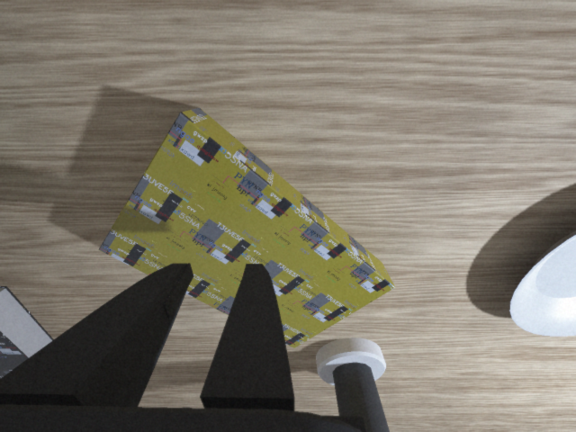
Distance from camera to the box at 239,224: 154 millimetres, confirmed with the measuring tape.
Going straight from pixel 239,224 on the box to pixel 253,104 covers 81 millimetres.
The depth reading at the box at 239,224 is 154 millimetres.
